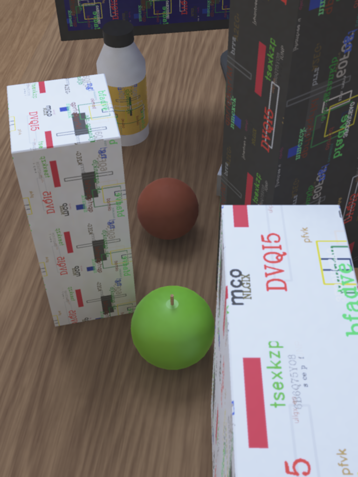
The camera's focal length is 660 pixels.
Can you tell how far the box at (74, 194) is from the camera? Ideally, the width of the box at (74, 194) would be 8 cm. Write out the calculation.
Physical size ≈ 6.9 cm
Edges: (24, 207), (125, 194)
Size in the image = √((125 − 24)² + (207 − 194)²) = 102 px
Depth = focal length × physical size / size in the image = 660 × 6.9 / 102 = 44.6 cm
